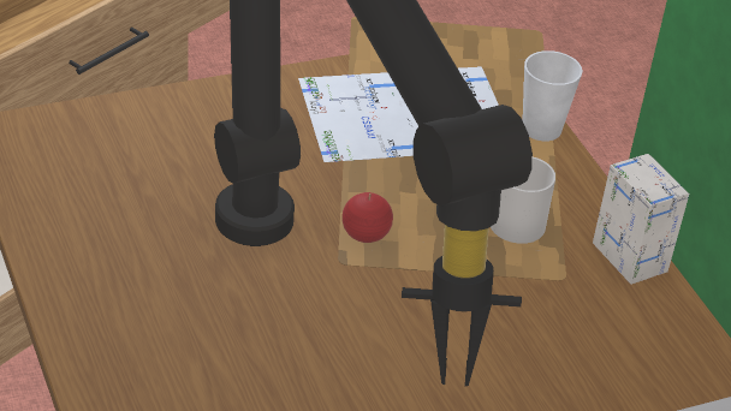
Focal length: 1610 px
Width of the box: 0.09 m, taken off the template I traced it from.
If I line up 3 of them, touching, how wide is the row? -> That would be 0.27 m.
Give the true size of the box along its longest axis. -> It's 0.13 m long.
